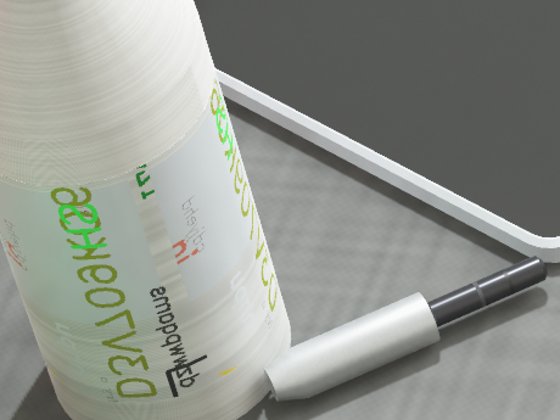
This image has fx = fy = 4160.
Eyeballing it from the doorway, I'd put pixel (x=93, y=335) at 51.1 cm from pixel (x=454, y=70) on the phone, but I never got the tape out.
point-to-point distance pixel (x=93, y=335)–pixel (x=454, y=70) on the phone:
13.6 cm
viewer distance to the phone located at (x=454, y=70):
103.7 cm
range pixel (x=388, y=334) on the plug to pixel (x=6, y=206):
9.9 cm
